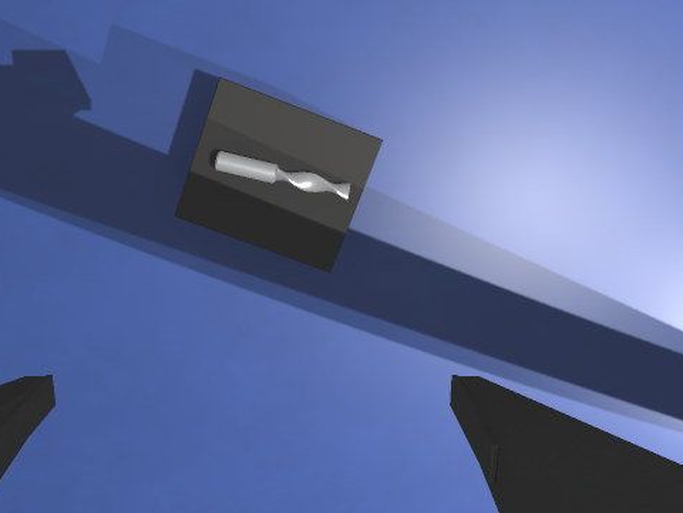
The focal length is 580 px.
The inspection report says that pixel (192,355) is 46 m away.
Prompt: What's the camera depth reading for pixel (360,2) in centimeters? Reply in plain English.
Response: Roughly 40.8 centimetres.

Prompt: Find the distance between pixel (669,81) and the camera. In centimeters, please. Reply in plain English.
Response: Roughly 43.8 centimetres.

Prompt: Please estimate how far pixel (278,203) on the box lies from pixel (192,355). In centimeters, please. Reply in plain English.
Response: Roughly 15.6 centimetres.

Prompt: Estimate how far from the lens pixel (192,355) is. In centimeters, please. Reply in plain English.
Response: That 46 m doesn't fit this picture. I'd estimate 46 centimetres.

